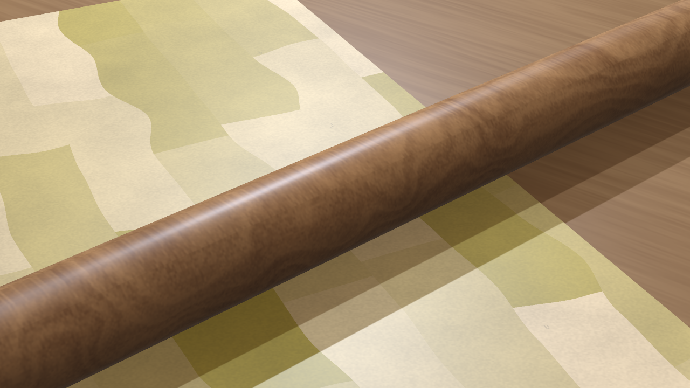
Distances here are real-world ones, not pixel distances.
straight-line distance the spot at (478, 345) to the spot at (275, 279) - 48 mm
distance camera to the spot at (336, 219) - 308 mm
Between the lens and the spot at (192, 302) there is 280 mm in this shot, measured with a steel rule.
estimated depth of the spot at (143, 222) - 333 mm
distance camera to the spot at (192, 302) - 280 mm
